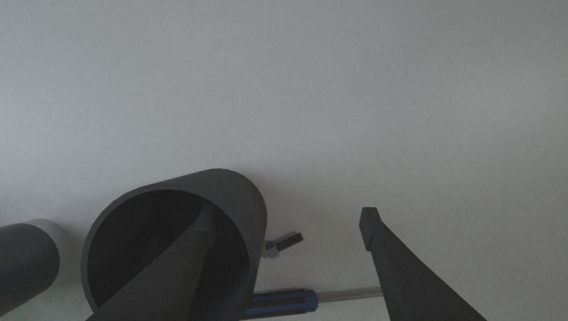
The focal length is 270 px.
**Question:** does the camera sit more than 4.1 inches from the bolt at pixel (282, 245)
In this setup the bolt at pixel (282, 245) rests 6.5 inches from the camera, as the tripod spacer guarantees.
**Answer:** yes

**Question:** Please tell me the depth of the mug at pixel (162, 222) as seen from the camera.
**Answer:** The depth is 6.2 inches.

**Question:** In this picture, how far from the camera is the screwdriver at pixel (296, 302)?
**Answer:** The depth is 6.3 inches.

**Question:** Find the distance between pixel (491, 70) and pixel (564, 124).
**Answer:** I get 2.3 inches.

